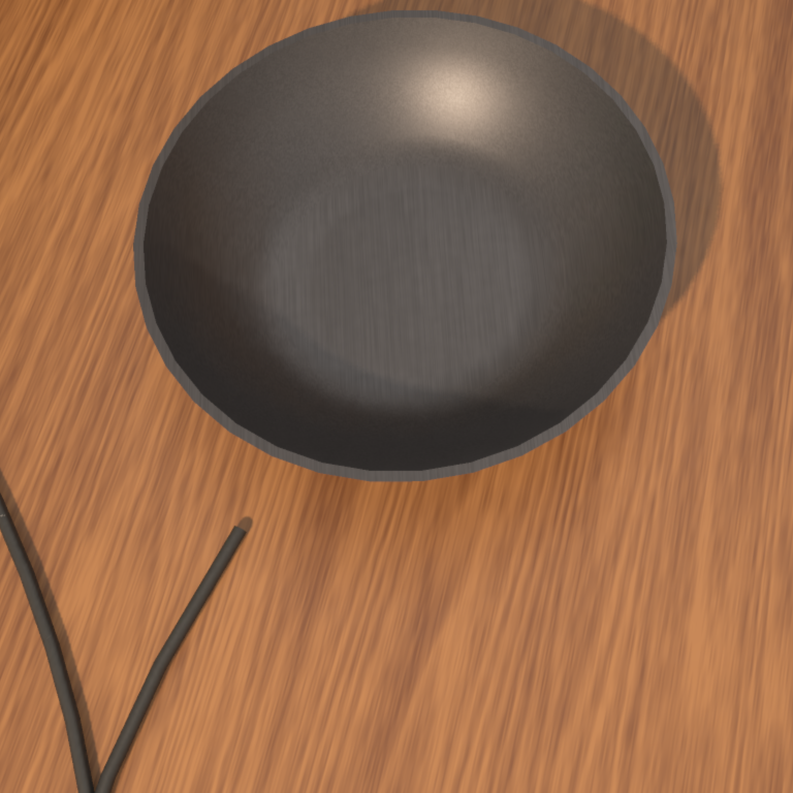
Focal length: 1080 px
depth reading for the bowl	14.1 inches
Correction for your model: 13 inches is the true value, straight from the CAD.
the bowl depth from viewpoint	13 inches
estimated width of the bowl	5.8 inches
